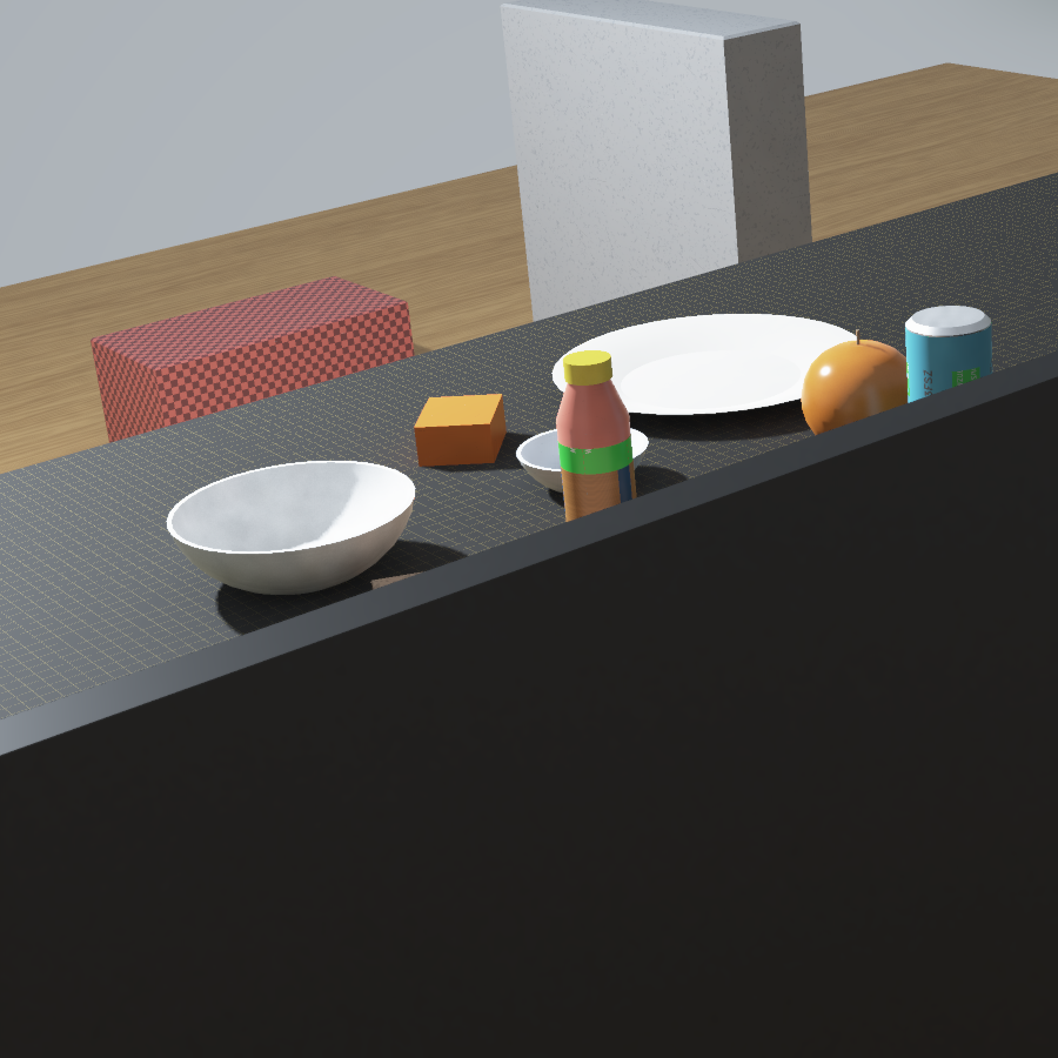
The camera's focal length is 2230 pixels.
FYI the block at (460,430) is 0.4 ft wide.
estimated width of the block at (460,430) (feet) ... 0.4
